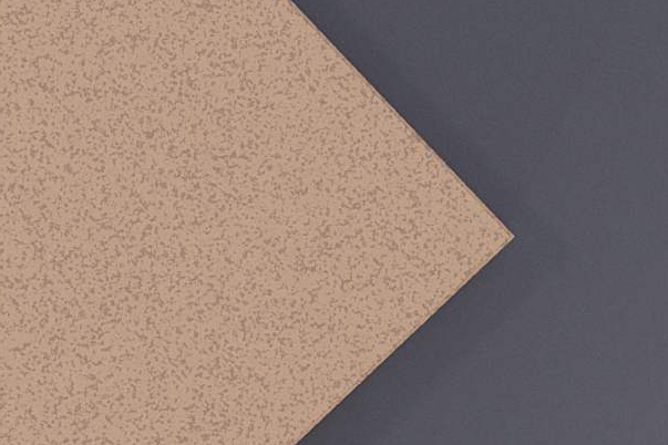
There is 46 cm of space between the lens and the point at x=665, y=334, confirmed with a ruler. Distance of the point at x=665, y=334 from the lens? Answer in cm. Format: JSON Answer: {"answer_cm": 46}
